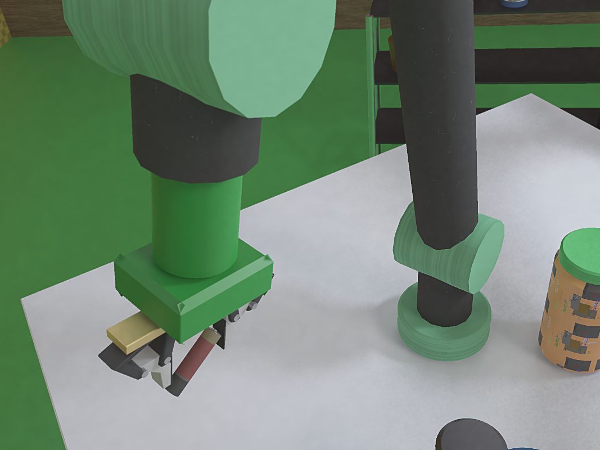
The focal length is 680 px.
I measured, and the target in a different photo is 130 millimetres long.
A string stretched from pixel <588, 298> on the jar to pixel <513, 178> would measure 364 millimetres.
